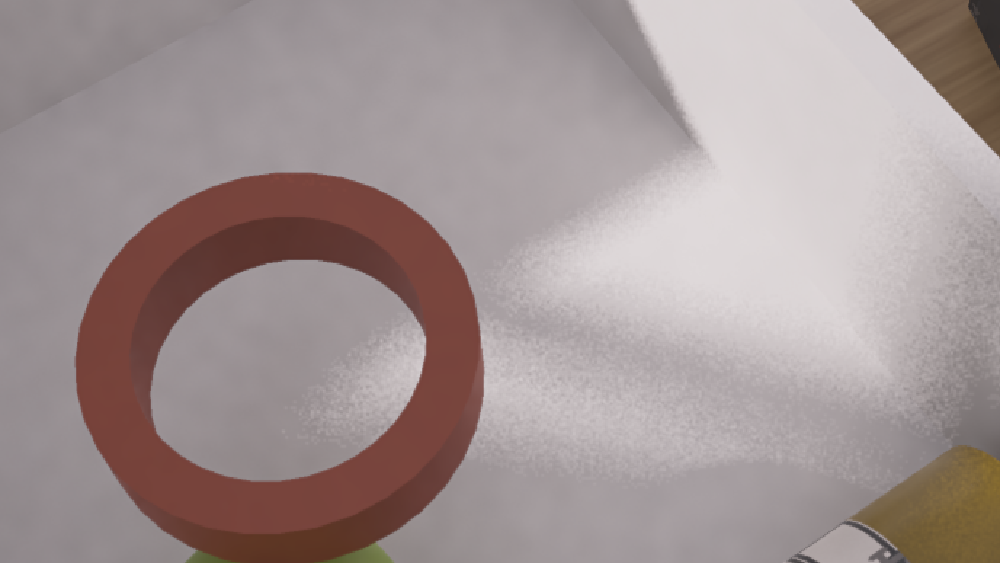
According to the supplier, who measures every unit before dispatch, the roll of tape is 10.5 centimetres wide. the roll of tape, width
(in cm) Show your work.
Real size = 10.5 cm, as given
Answer: 10.5 cm
